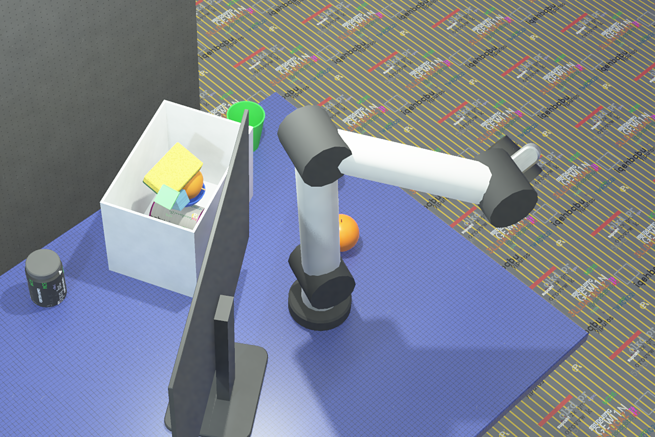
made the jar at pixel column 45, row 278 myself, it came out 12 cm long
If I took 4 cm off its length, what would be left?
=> That would be 8 cm.
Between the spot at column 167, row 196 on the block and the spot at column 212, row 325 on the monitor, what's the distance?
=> The 3D distance between the spot at column 167, row 196 on the block and the spot at column 212, row 325 on the monitor comes to 38 cm.
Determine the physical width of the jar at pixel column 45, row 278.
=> In reality, the jar at pixel column 45, row 278 is 7 cm wide.
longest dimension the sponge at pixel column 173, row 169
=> The span of the sponge at pixel column 173, row 169 along its longest direction is 11 cm.
